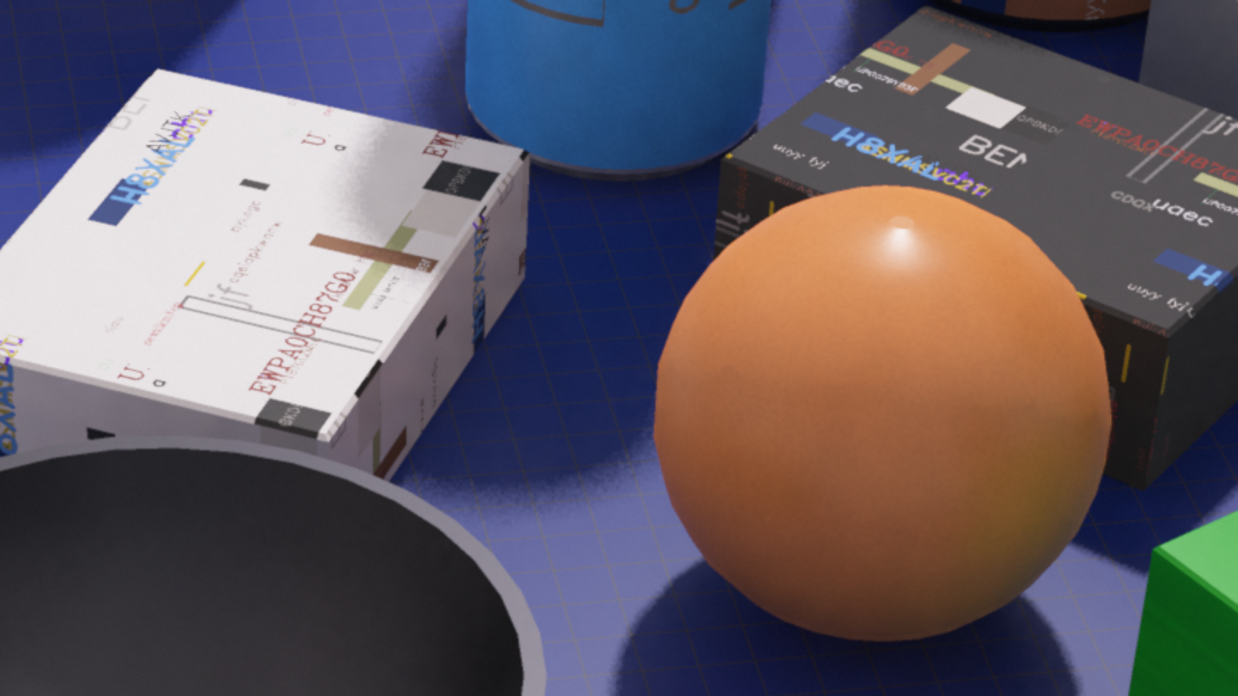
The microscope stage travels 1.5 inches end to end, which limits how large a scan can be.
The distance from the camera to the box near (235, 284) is 24.4 inches.
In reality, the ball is 2.6 inches wide.
